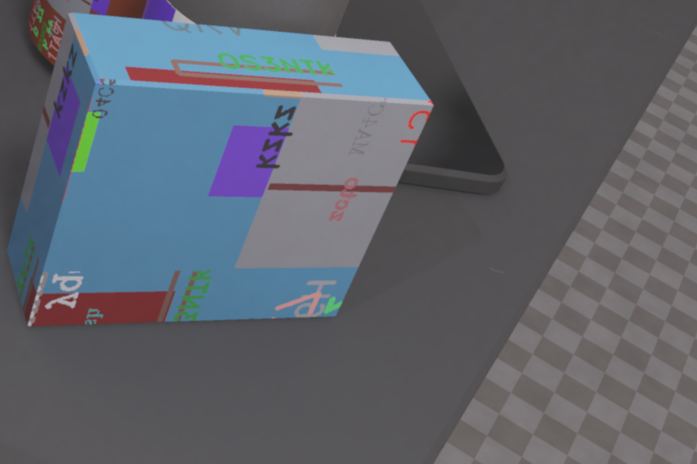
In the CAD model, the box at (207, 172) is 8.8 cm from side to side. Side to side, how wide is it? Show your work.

Actual size = 8.8 cm (your figure)
No estimate is needed, so the answer is 8.8 cm.
